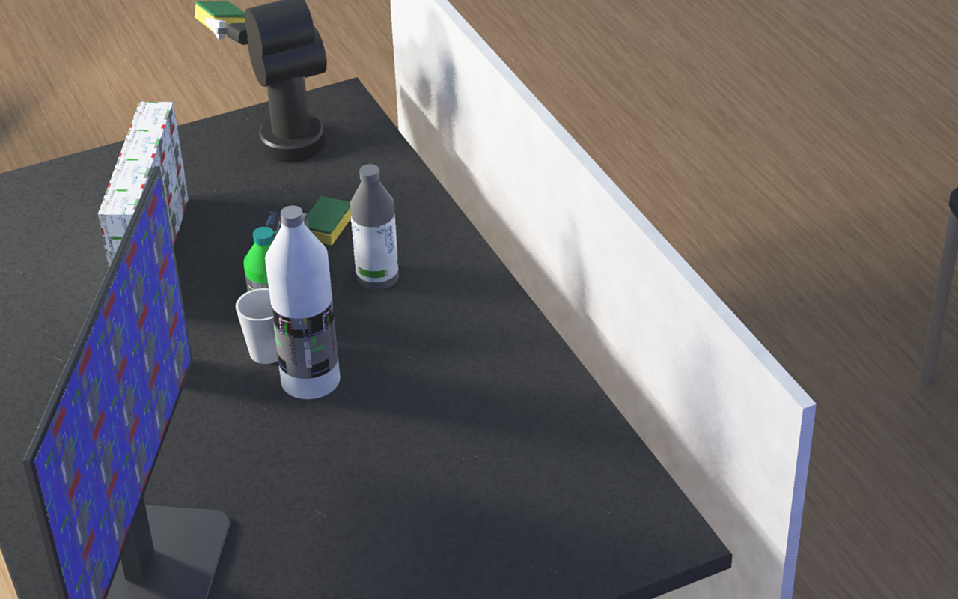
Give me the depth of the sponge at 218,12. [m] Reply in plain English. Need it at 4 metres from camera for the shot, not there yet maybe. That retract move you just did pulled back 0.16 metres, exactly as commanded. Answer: The z-distance from the camera to the sponge at 218,12 is 3.34 metres.
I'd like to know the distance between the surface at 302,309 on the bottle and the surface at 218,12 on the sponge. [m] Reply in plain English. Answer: In the real scene, the surface at 302,309 on the bottle and the surface at 218,12 on the sponge are separated by 0.97 metres, point to point.
